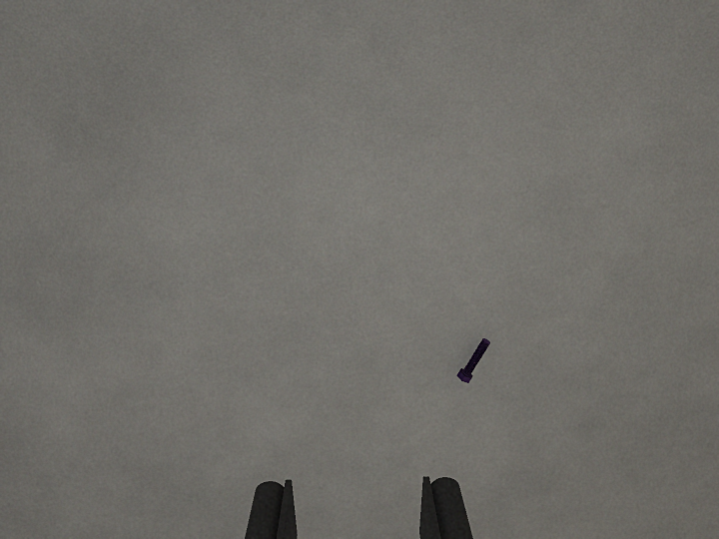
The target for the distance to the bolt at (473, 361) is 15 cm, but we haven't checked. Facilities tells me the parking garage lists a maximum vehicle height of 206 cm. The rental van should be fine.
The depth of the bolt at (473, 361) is 20 cm.
